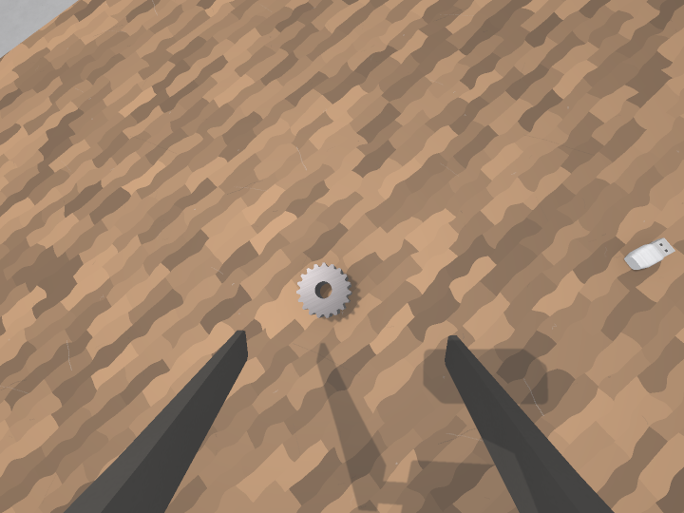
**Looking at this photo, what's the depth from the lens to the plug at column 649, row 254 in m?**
~0.186 m

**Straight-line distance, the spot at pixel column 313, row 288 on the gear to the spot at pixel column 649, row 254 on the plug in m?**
~0.256 m

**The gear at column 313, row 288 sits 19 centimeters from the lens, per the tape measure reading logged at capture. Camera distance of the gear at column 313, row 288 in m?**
0.19 m

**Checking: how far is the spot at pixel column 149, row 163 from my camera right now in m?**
~0.252 m

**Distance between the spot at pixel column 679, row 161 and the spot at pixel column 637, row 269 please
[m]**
~0.108 m

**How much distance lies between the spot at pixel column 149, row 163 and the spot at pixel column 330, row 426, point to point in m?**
~0.3 m

